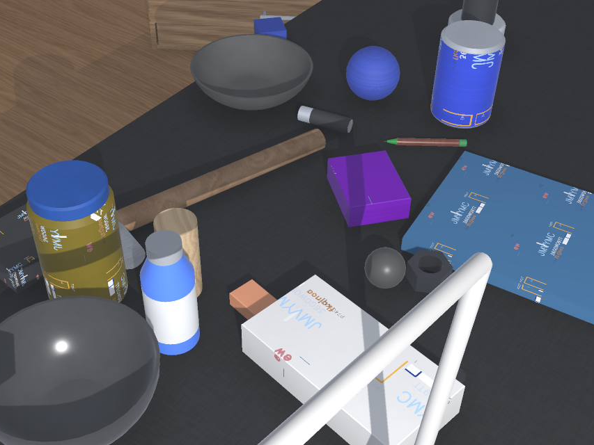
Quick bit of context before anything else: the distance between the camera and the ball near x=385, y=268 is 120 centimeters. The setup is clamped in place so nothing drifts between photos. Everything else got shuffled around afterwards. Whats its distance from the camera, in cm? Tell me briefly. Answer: Seen from the camera, the ball near x=385, y=268 lies at a depth of 120 centimeters.
